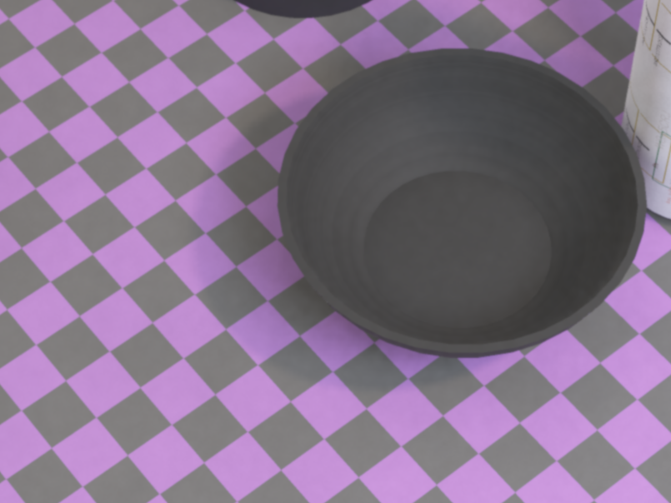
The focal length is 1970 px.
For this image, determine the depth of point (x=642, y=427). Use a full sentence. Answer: Relative to the camera, point (x=642, y=427) sits at a depth of 65.1 centimetres.
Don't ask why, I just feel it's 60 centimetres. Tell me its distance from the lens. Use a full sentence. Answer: The depth at point (x=642, y=427) is 65.1 centimetres.
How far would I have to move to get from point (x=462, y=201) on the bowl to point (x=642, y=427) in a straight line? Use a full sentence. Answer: A string stretched from point (x=462, y=201) on the bowl to point (x=642, y=427) would measure 10.4 centimetres.
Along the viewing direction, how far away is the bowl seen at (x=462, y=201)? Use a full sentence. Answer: The z-distance from the camera to the bowl seen at (x=462, y=201) is 69.5 centimetres.
